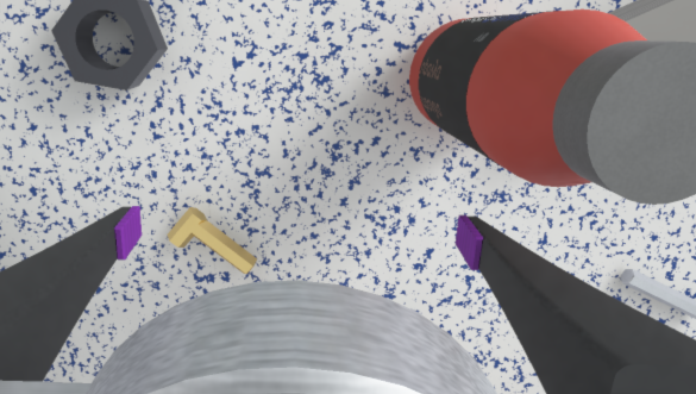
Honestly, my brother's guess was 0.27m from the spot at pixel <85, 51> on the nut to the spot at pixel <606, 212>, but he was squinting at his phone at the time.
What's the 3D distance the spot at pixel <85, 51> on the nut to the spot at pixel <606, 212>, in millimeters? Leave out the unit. 218
